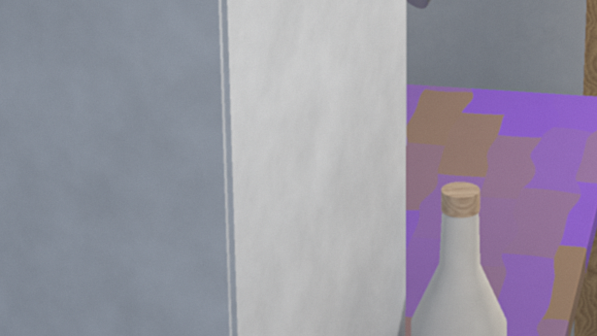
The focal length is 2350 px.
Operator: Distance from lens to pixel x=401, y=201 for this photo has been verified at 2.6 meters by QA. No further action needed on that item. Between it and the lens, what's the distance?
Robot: 2.6 meters
